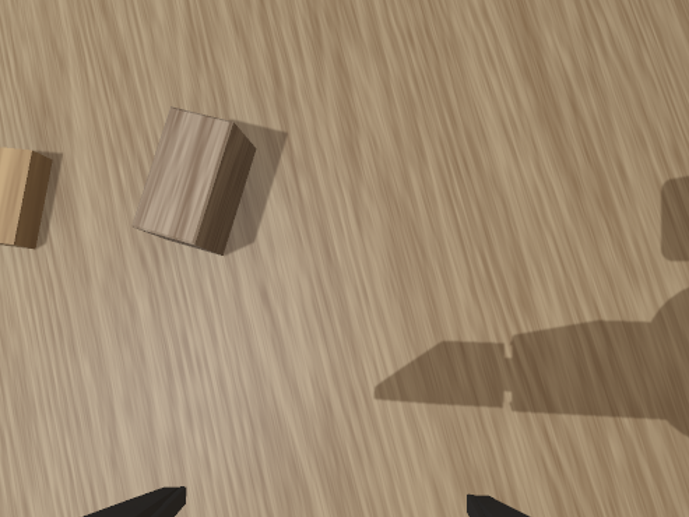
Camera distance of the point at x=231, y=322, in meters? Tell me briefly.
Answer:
About 0.262 m from the camera.
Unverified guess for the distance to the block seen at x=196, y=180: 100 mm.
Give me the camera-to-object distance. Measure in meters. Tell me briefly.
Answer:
I'd say 0.235 m.
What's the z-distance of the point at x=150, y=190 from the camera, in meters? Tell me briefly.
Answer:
I'd estimate 0.237 m.
